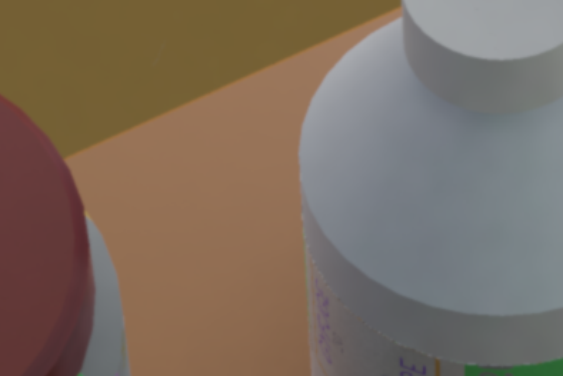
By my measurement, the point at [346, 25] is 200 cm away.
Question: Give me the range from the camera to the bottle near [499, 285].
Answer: 64.3 cm

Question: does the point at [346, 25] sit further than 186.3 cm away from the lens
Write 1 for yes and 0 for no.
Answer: 1

